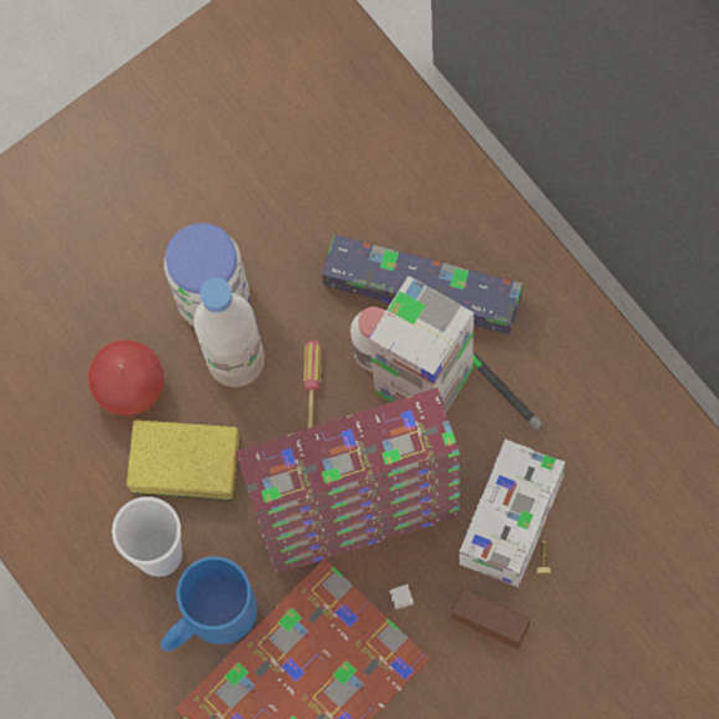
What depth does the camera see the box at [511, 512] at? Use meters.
approx. 2.55m
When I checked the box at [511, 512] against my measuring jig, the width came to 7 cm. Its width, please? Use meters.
0.07m
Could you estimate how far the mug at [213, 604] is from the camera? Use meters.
approx. 2.8m
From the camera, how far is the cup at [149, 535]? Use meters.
approx. 2.82m
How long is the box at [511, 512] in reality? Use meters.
approx. 0.14m
